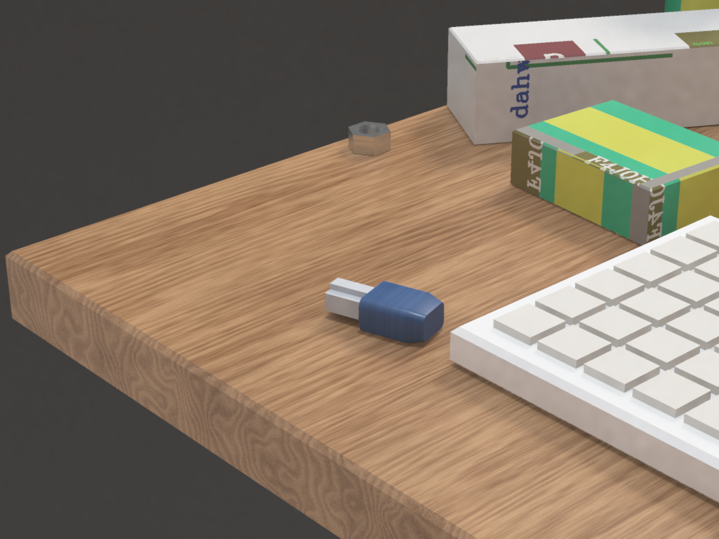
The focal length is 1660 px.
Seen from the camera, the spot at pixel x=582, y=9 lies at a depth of 130.8 centimetres.
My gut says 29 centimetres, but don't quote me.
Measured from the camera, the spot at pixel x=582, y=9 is 130.8 centimetres away.
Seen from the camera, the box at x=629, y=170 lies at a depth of 61.1 centimetres.
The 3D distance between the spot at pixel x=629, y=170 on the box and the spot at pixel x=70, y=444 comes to 59.3 centimetres.
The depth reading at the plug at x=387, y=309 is 54 centimetres.
